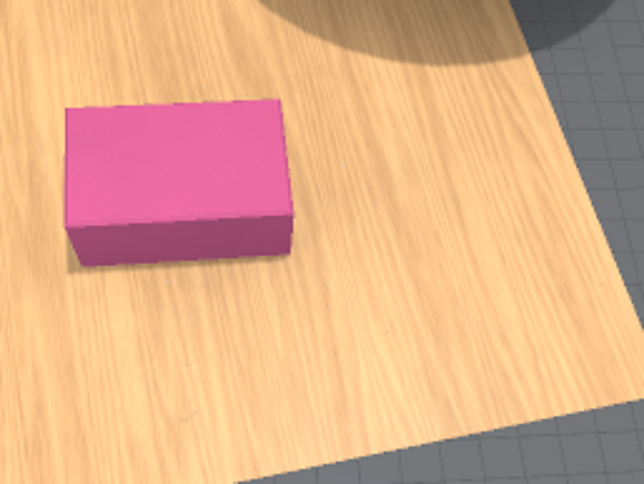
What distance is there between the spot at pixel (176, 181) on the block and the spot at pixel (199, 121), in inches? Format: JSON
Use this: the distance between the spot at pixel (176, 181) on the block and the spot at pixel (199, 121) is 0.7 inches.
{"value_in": 0.7}

